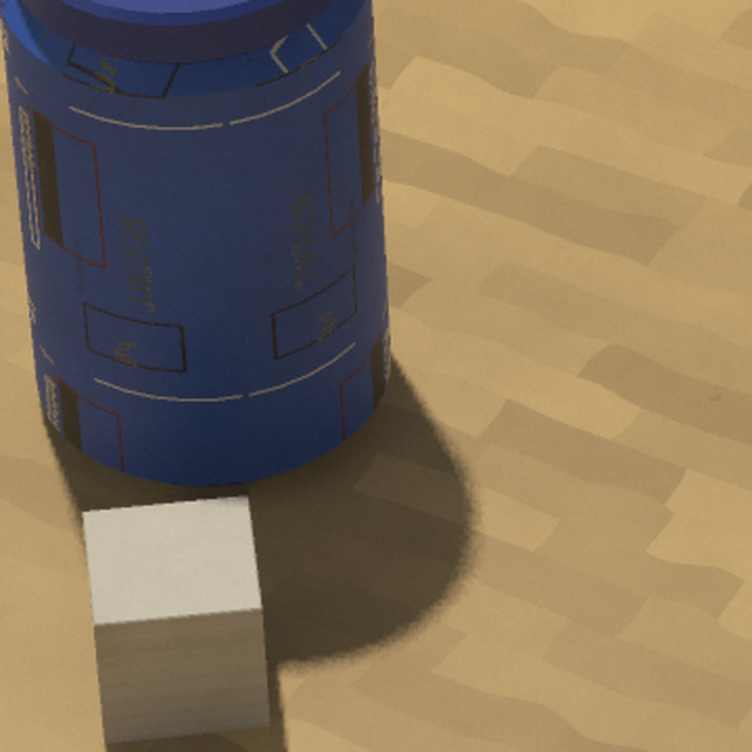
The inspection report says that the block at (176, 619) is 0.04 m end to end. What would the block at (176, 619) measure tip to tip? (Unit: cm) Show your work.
Physical size ~ 4.0 cm (given)
No estimate is needed, so the answer is 4.0 cm.
